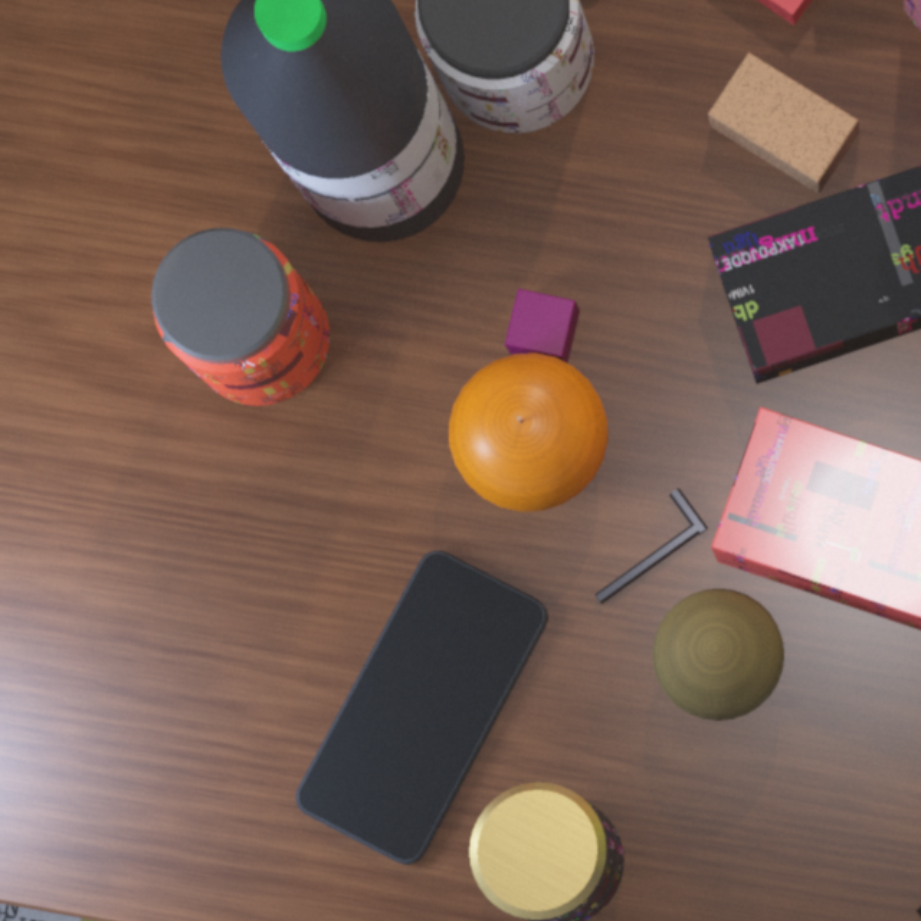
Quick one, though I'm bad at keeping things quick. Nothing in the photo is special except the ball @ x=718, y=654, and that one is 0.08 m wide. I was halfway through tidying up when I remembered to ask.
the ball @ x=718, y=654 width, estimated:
0.08 m
